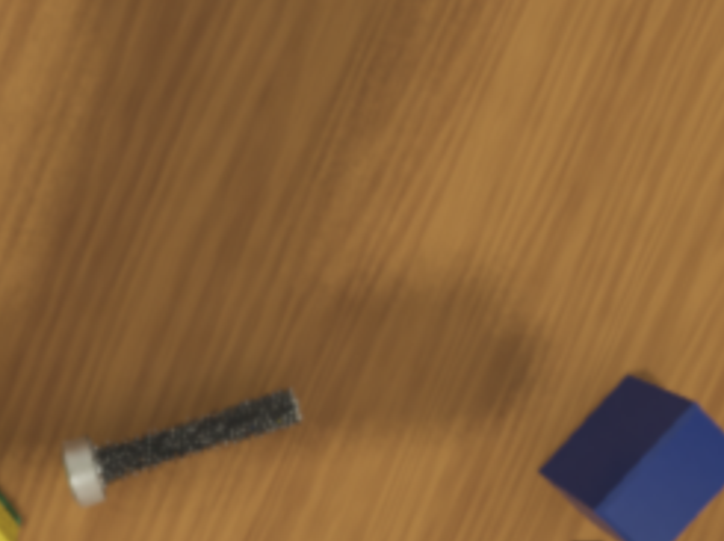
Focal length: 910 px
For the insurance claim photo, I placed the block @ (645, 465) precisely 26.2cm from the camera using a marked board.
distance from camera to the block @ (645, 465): 26.2cm
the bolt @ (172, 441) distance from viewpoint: 24.5cm
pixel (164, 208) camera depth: 24.9cm
